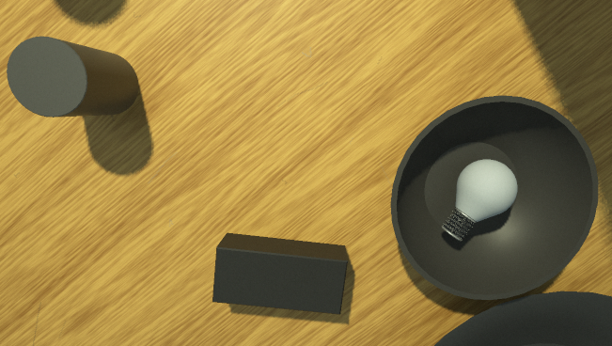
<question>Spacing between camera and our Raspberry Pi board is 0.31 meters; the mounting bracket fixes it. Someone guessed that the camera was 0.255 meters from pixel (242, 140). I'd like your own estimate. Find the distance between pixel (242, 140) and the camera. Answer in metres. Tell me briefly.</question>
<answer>The range from the camera to pixel (242, 140) is 0.231 meters.</answer>
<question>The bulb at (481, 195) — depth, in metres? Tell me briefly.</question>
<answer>Seen from the camera, the bulb at (481, 195) lies at a depth of 0.197 meters.</answer>
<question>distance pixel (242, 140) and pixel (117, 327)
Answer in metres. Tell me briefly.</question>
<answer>The segment joining pixel (242, 140) and pixel (117, 327) has a length of 0.143 meters.</answer>
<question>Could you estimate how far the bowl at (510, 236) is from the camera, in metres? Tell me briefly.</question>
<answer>The camera sees the bowl at (510, 236) at a depth of 0.224 meters.</answer>
